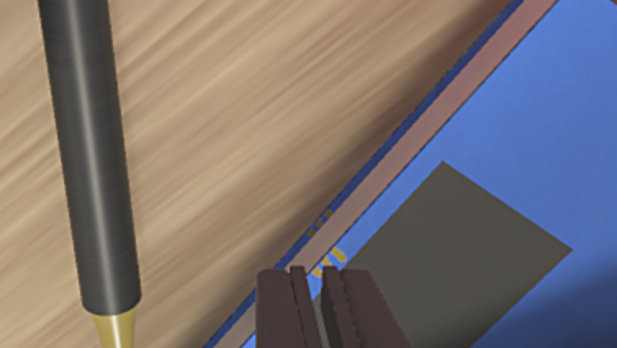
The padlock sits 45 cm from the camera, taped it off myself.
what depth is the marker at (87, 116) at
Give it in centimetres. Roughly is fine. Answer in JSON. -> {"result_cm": 15}
